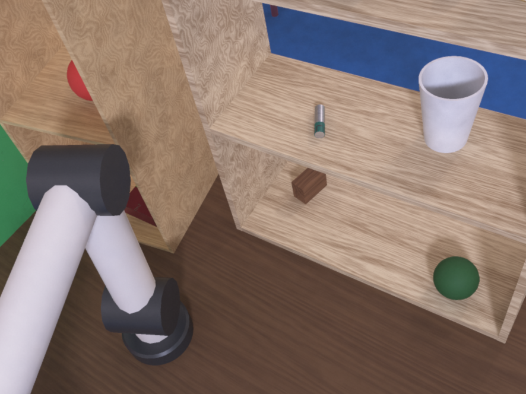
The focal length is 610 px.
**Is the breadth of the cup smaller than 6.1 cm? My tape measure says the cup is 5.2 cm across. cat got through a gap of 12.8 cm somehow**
yep

